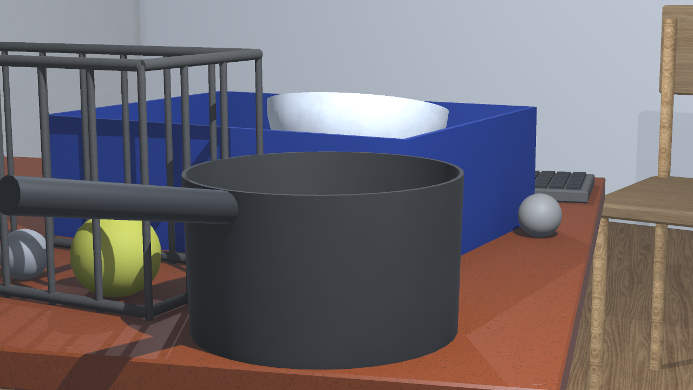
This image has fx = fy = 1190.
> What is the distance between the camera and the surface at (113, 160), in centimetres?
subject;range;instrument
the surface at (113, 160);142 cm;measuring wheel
142
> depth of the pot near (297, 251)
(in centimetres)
94.8
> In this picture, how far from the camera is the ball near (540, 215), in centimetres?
143.9
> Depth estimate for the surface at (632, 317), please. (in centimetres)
407.5
